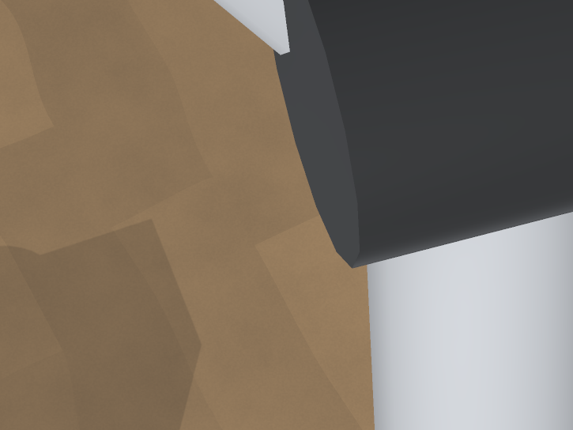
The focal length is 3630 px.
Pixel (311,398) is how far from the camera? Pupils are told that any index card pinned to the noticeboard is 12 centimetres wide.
125.3 centimetres
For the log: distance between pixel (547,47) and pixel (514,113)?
1.4 centimetres
